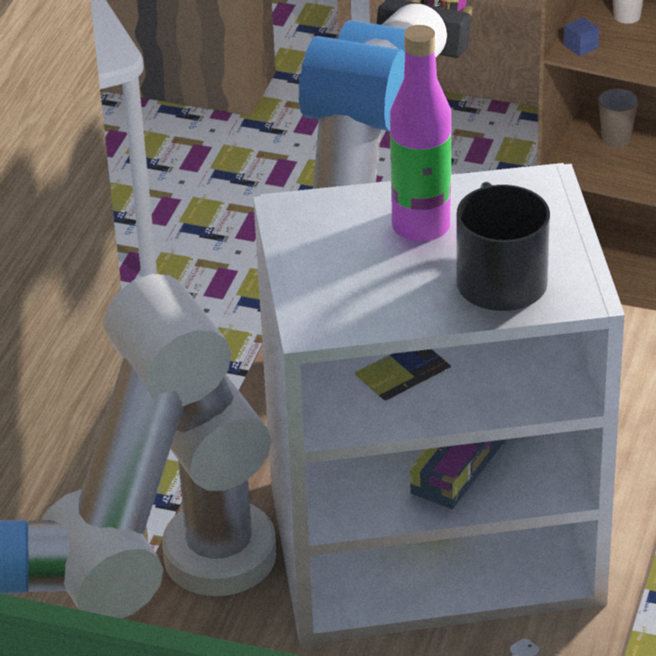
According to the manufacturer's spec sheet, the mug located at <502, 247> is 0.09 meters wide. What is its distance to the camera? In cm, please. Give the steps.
Real span ≈ 9.0 cm (your figure)
Edges: (456, 245), (548, 247)
Span in pixels = sqrt((548 - 456)^2 + (247 - 245)^2) = 92 px
Focal length ≈ 2540 px
Distance = focal length * real span / span in pixels = 2540 * 9.0 / 92 = 248.5 cm
